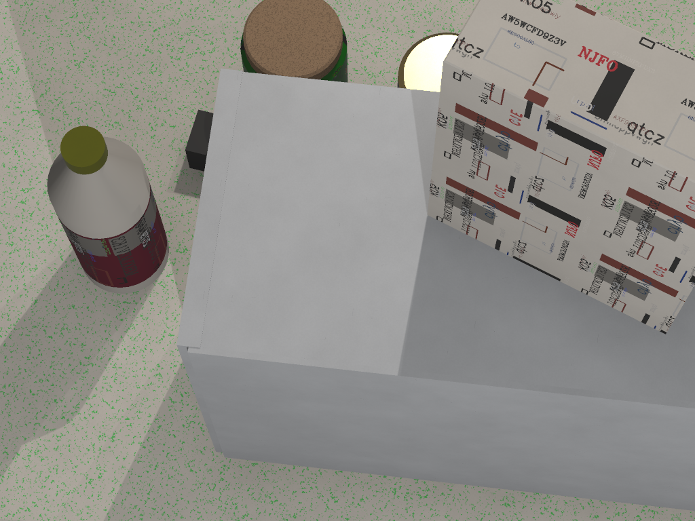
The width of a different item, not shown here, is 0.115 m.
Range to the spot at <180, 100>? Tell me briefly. Roughly 1.329 m from the viewpoint.
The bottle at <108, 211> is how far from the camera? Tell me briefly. I'd estimate 1.131 m.
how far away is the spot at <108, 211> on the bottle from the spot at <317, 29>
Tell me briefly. It comes to 0.22 m.
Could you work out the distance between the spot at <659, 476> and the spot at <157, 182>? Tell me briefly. About 0.459 m.
